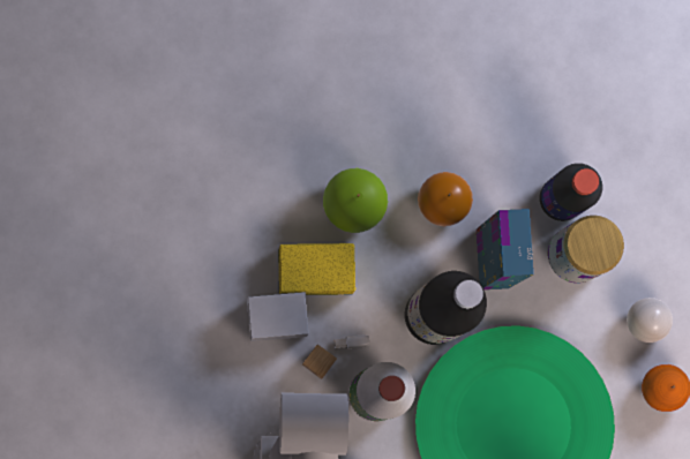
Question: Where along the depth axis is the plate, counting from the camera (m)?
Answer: 2.25

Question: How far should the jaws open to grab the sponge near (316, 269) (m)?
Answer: 0.06

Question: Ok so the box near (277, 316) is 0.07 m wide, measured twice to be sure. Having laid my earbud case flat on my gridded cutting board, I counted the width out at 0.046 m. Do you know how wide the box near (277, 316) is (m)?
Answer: 0.07

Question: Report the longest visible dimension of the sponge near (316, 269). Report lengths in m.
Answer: 0.09

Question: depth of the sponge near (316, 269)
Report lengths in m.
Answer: 2.17

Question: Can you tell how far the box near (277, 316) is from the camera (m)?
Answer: 2.15

